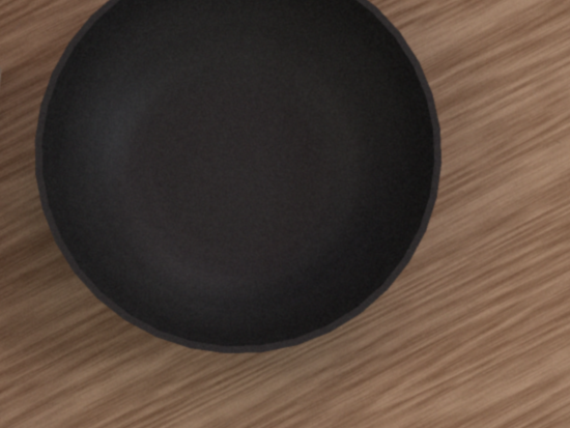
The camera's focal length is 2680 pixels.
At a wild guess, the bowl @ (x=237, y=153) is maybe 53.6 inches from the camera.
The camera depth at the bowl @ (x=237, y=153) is 45.6 inches.
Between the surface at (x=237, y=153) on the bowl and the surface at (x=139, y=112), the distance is 1.8 inches.
